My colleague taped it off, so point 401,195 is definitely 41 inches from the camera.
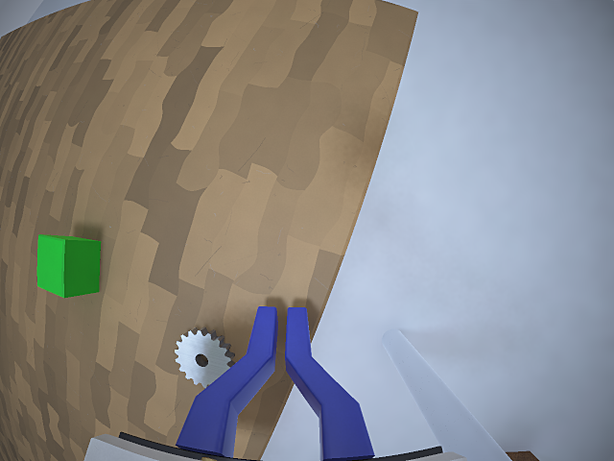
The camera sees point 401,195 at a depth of 41 inches.
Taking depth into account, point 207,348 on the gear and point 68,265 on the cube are 4 inches apart.
